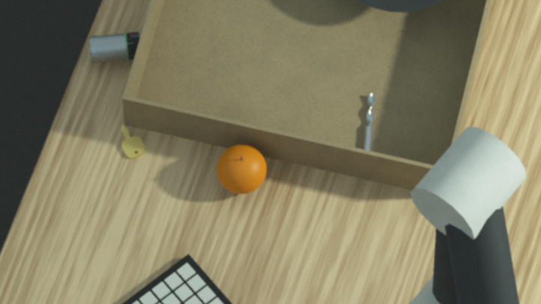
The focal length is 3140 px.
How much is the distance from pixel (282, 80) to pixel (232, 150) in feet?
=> 0.5 feet.
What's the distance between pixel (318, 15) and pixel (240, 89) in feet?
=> 0.5 feet.
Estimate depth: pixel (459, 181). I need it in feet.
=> 10.7 feet.
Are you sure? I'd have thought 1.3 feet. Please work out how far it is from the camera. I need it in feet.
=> 10.7 feet.
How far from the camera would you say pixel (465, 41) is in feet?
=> 12.7 feet.
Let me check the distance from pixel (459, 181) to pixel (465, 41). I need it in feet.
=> 2.1 feet.
